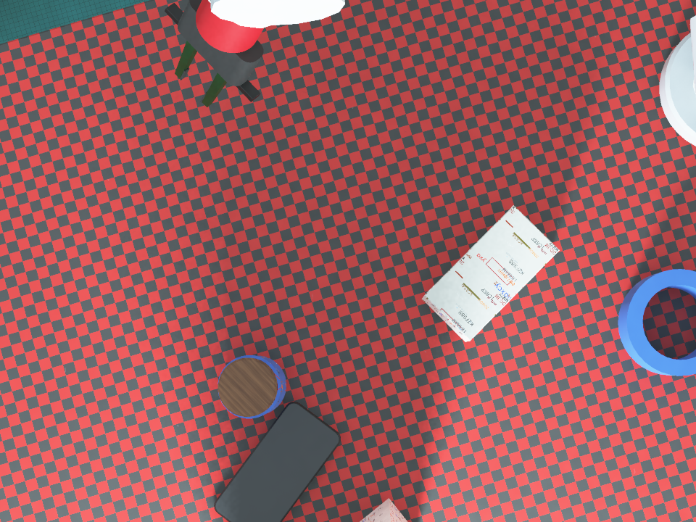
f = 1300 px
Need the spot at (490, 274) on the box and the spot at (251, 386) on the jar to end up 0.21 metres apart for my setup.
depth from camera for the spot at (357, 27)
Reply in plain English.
It's about 1.39 metres away.
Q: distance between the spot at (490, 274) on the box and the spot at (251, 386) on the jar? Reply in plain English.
About 0.26 metres, straight-line.
